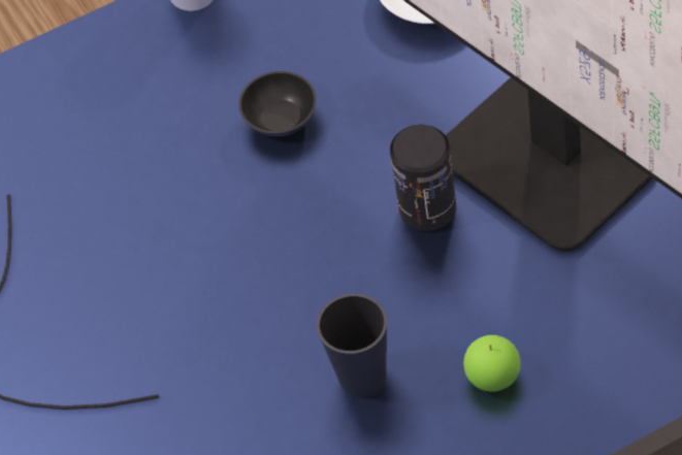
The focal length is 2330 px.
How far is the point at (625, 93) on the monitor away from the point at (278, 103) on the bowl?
0.51 m.
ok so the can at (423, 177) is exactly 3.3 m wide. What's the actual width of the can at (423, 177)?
3.3 m can't be right. It looks like about 0.06 m.
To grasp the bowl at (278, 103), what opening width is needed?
0.09 m.
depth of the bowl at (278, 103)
2.74 m.
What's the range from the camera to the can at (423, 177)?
2.56 m.
